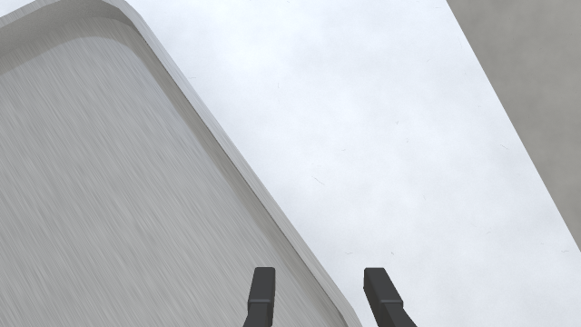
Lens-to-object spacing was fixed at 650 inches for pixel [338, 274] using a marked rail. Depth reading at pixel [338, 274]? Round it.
That 650 inches doesn't fit this picture. I'd estimate 8 inches.
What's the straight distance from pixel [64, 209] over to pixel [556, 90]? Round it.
Roughly 21 inches.
